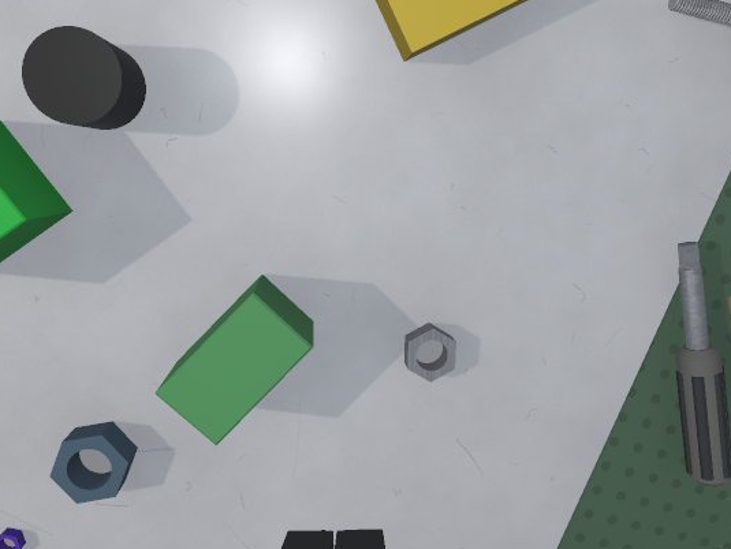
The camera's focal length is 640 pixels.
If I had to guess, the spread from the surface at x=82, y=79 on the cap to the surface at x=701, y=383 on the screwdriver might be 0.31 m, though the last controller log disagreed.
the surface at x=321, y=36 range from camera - 0.24 m.
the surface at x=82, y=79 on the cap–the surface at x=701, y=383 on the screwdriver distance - 0.26 m.
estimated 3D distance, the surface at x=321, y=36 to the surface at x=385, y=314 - 0.11 m.
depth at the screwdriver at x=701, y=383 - 0.26 m.
